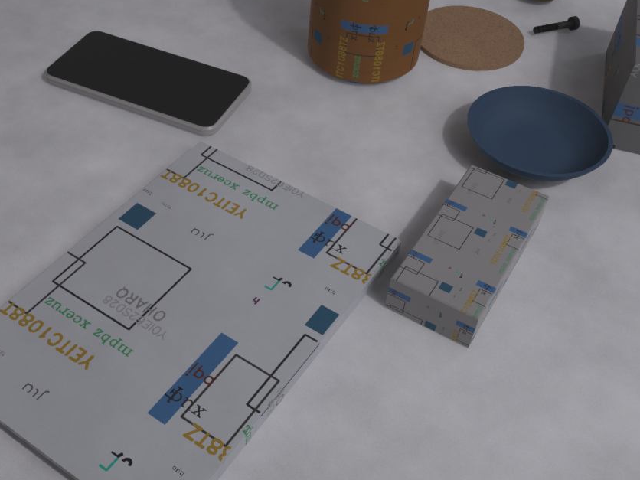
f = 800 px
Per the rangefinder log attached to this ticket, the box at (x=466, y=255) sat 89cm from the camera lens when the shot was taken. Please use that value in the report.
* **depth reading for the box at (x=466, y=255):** 89cm
